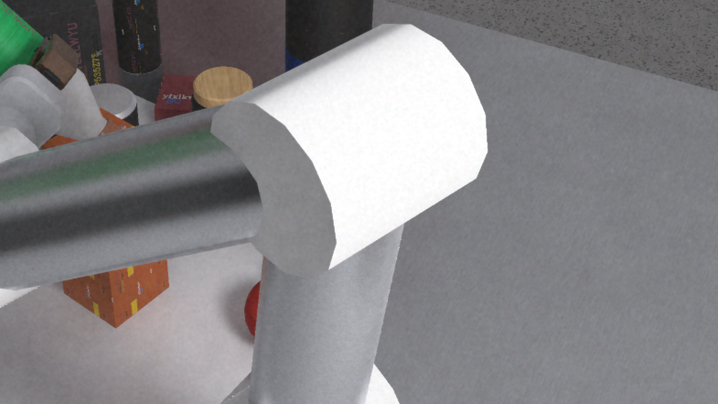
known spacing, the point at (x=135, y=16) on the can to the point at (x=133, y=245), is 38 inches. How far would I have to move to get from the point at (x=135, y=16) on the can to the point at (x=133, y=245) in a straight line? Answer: 38 inches, going by the figure you gave.
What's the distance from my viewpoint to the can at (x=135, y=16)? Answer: The depth is 68.1 inches.
